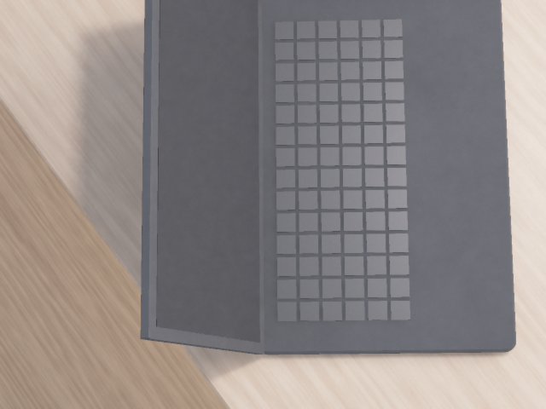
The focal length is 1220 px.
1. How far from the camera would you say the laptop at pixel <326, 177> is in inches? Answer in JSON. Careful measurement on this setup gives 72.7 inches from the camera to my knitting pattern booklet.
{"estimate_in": 41.1}
